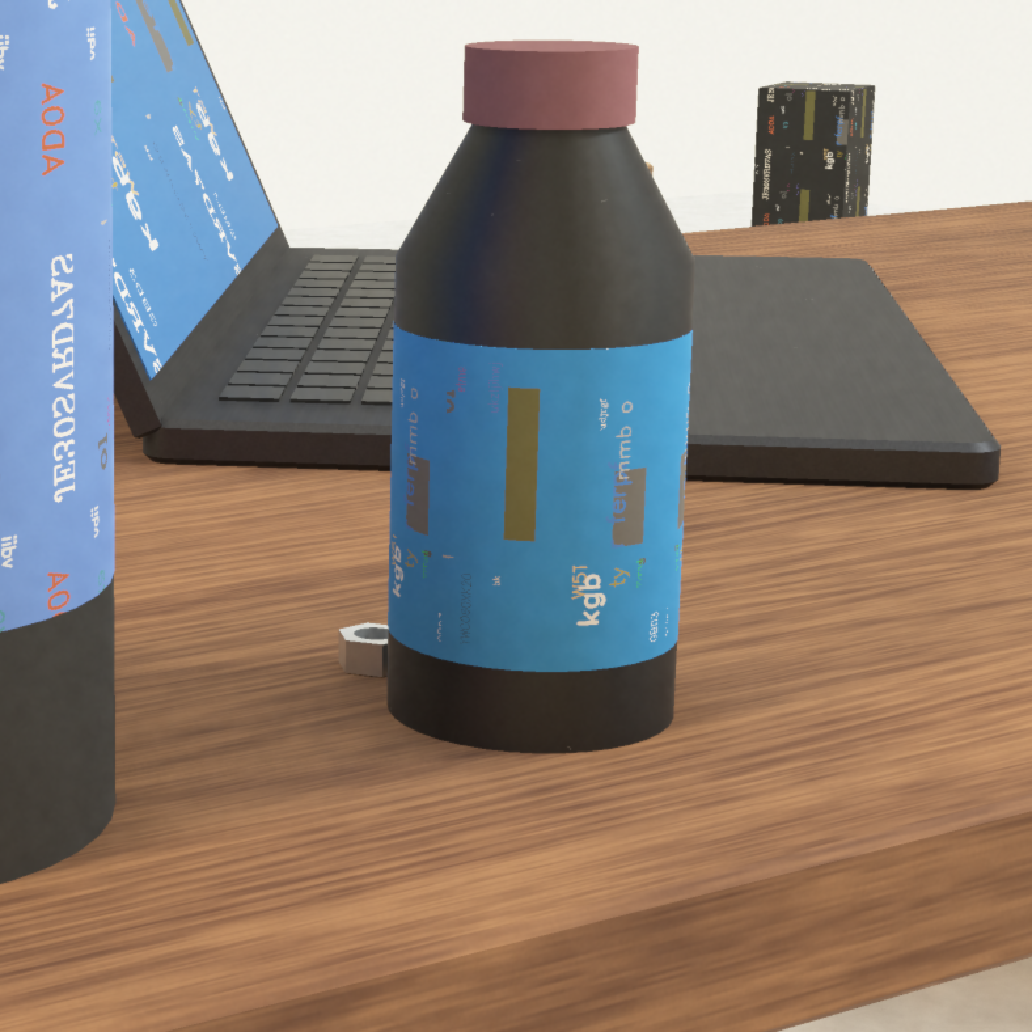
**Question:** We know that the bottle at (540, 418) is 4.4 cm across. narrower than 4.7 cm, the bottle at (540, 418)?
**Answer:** Yes

